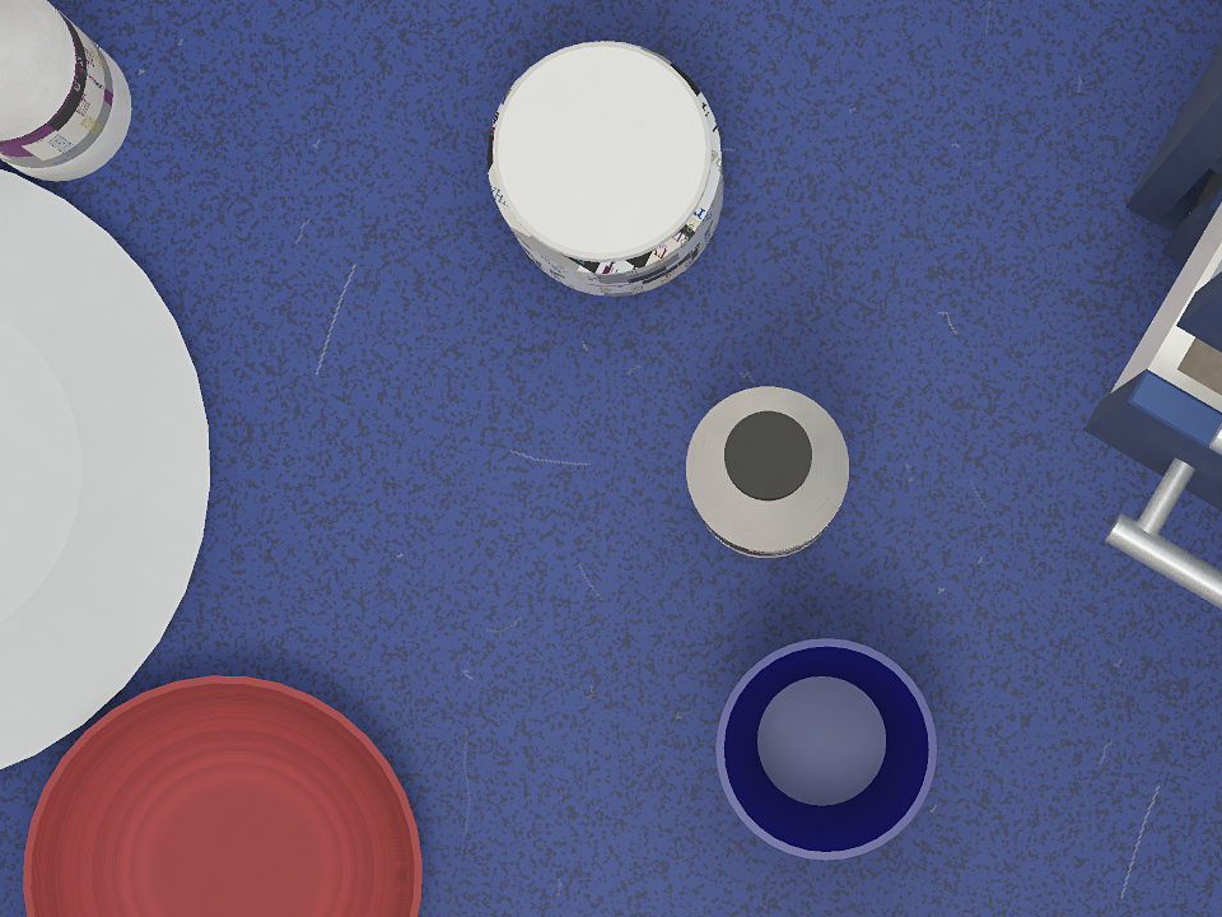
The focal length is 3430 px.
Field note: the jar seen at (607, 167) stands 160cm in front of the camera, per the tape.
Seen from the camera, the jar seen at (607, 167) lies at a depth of 160cm.
